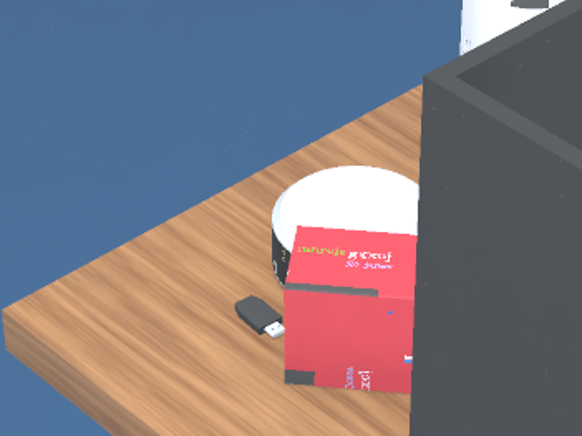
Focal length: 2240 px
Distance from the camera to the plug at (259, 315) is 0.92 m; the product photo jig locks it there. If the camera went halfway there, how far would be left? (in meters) 0.46
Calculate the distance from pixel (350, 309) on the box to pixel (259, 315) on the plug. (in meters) 0.07
